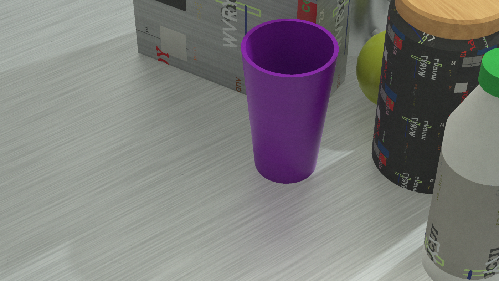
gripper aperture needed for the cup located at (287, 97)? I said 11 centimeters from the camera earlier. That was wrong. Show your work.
Distance from the camera ~ 64.7 cm
Edges: (246, 92), (327, 108)
Size in pixels = sqrt((327 - 246)**2 + (108 - 92)**2) = 83 px
Focal length ~ 950 px
True size = distance from the camera * size in pixels / focal length = 64.7 * 83 / 950 = 5.7 cm
